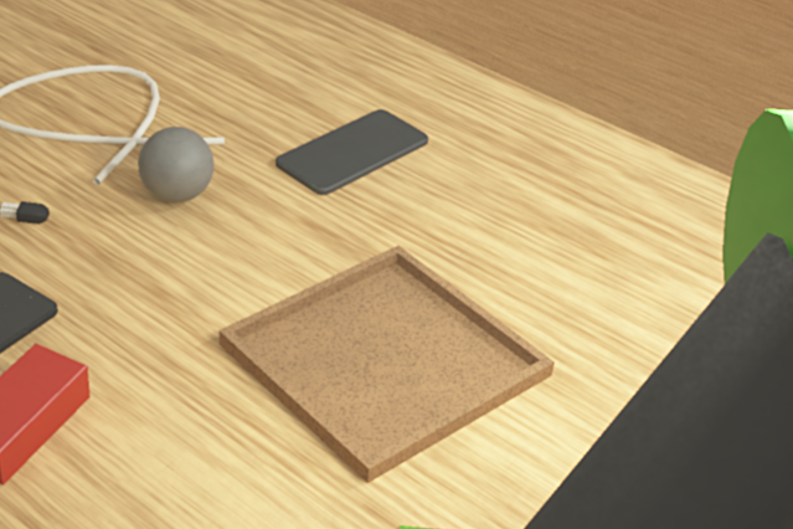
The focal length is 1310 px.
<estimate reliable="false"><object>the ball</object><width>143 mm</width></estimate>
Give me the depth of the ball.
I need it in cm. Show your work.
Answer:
True span ≈ 6.4 cm
Opposite edges: (138, 164), (212, 164)
Apparent span = 212 - 138 = 74 px
Distance from the camera = focal length × true span / apparent span = 1310 × 6.4 / 74 = 113.3 cm
